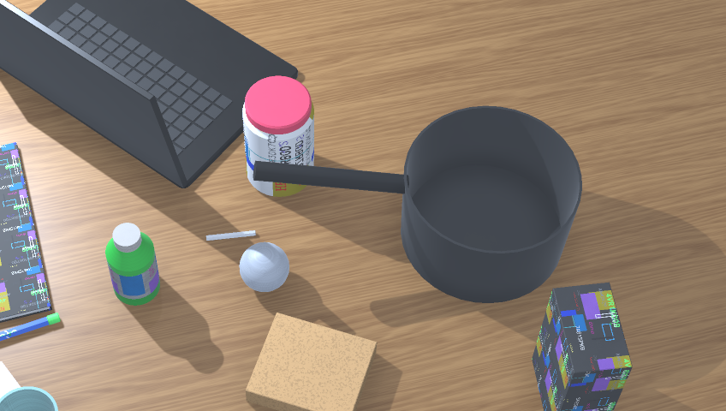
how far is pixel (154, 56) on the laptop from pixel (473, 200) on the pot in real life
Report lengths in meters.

0.45 m

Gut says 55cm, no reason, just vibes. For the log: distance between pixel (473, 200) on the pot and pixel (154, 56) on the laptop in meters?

0.45 m

